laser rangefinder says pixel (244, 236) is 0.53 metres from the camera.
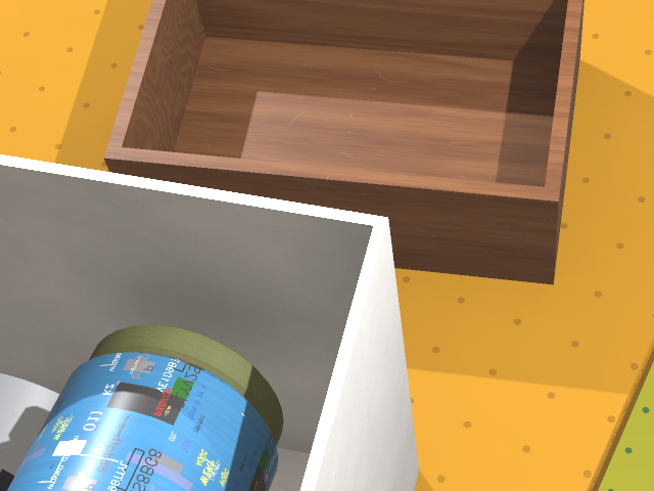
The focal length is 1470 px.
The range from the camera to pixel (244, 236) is 0.53 metres.
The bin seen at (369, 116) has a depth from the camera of 0.795 metres.
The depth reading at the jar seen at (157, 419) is 0.524 metres.
